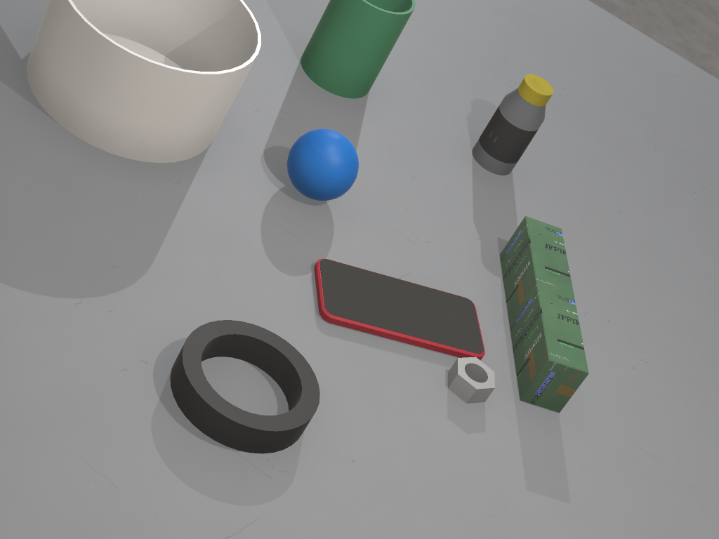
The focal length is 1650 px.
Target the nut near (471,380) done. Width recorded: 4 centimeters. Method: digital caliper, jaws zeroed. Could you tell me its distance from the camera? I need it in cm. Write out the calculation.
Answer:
True size = 4.0 cm (as stated)
Endpoints: (452, 365), (489, 394)
Size in the image = √((489 − 452)² + (394 − 365)²) = 47 px
Depth = focal length × true size ÷ size in the image = 1650 × 4.0 ÷ 47 = 140.4 cm
